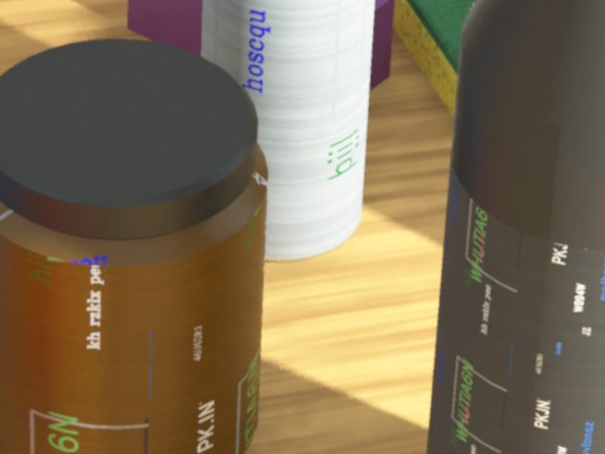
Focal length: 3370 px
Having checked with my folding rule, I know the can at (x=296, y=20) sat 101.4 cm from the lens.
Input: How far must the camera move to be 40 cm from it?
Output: 61.4 cm.
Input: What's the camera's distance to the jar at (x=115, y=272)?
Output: 92.1 cm.
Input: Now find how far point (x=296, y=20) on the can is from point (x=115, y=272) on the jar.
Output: 12.9 cm.
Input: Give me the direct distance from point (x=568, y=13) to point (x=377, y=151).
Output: 31.2 cm.
